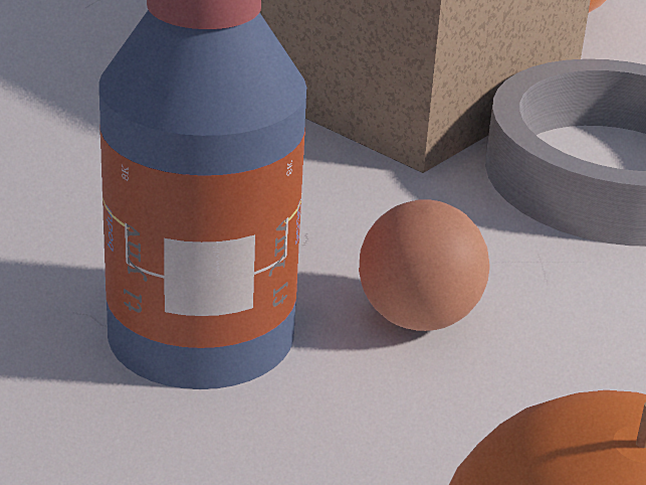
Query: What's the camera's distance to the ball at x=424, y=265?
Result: Approximately 0.422 m.
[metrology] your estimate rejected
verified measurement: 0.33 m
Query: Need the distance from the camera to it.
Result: 0.33 m.
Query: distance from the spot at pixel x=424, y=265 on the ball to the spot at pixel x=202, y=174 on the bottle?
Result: Approximately 0.061 m.
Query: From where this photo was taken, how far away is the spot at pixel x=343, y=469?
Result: Approximately 0.308 m.
